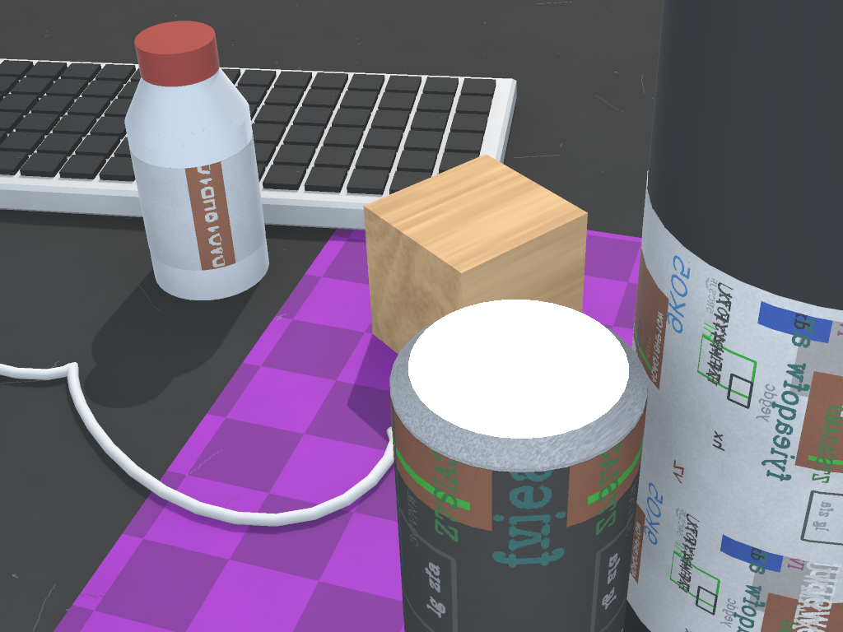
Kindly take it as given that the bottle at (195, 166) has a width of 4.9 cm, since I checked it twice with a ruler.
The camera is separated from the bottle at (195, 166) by 48.8 cm.
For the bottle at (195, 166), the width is 4.9 cm.
